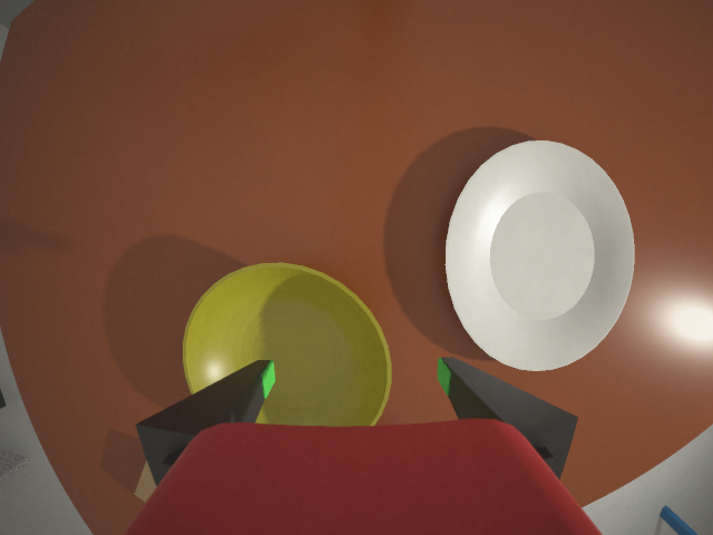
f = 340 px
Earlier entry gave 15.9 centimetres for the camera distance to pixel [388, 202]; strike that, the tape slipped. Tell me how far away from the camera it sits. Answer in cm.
around 26.5 centimetres
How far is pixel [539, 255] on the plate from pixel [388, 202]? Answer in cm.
around 13.9 centimetres
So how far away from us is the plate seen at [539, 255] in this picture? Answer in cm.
around 26.2 centimetres
